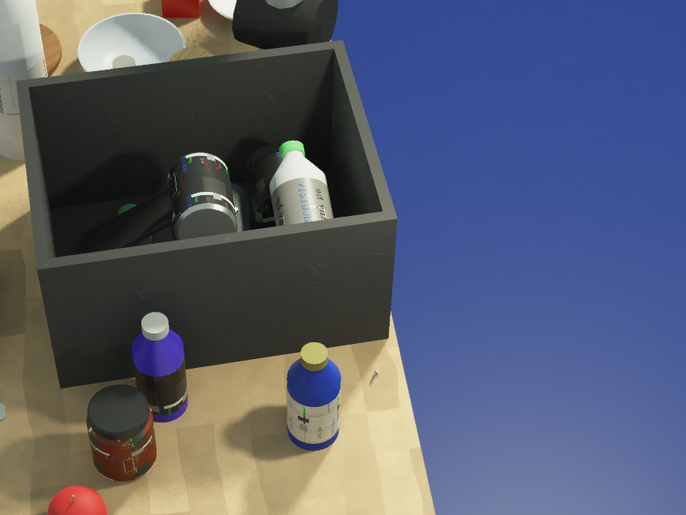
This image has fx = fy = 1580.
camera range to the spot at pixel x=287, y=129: 2.03 m.
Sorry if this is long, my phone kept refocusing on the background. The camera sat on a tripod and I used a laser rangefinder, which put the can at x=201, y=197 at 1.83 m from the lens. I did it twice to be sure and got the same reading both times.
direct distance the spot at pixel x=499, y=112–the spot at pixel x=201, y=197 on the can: 1.79 m.
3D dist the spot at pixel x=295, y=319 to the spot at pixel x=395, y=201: 1.5 m.
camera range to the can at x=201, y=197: 1.83 m.
